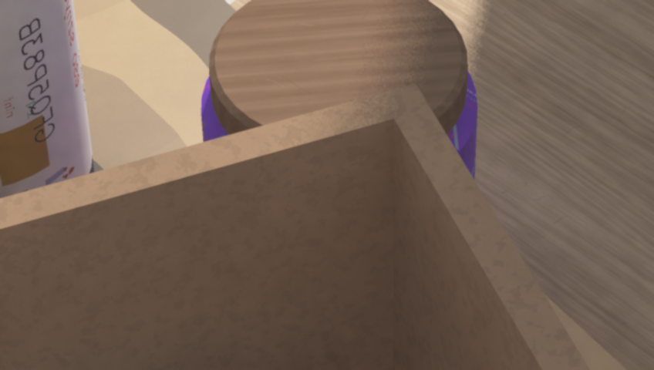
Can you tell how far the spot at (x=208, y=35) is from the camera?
36 in

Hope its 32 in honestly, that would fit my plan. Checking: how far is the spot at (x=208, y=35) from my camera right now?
36 in

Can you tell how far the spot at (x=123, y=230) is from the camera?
24.6 in

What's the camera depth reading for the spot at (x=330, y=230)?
25.8 in

